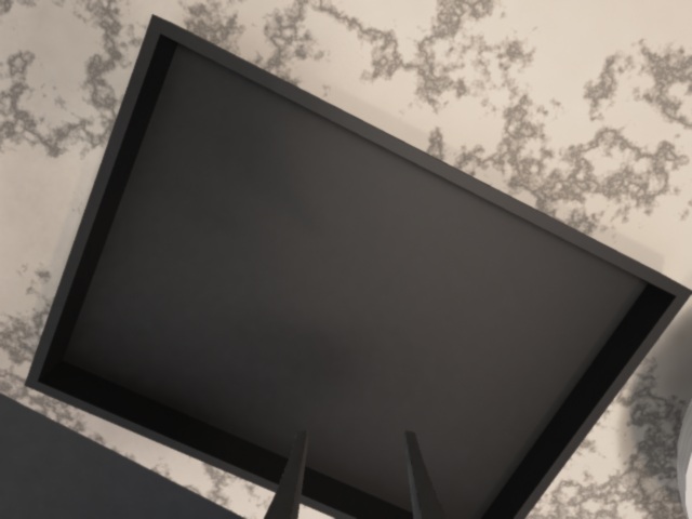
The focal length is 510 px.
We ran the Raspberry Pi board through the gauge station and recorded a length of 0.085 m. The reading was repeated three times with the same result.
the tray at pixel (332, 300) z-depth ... 0.279 m
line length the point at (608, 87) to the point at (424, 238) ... 0.113 m
